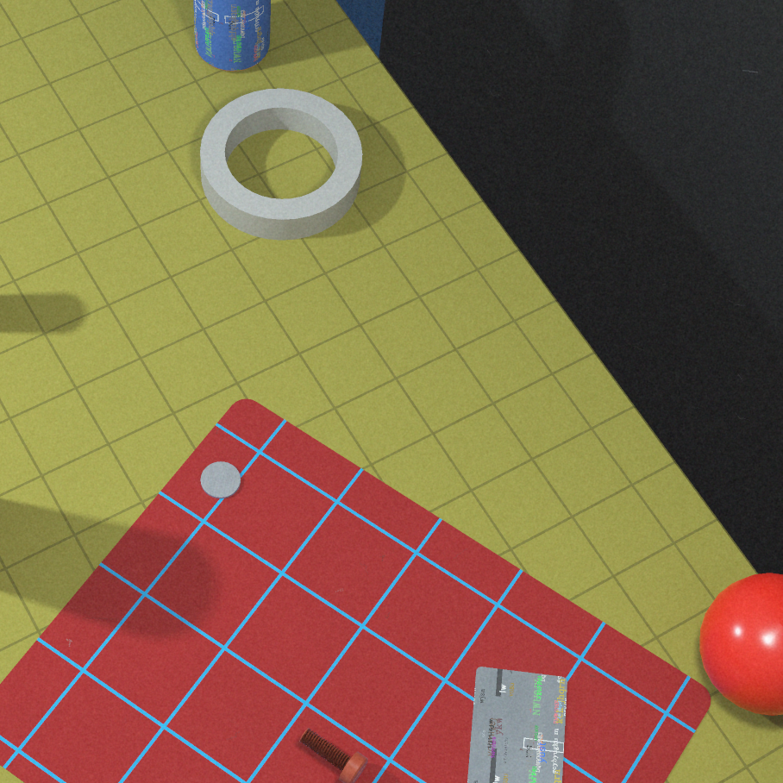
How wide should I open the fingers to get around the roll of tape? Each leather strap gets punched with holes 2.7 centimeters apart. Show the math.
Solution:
Distance from the camera: about 115.2 cm
Edge pixels: (201, 164), (360, 164)
Size in pixels = 360 - 201 = 159 px
Focal length: about 1720 px
Physical size = distance from the camera * size in pixels / focal length = 115.2 * 159 / 1720 = 10.6 cm
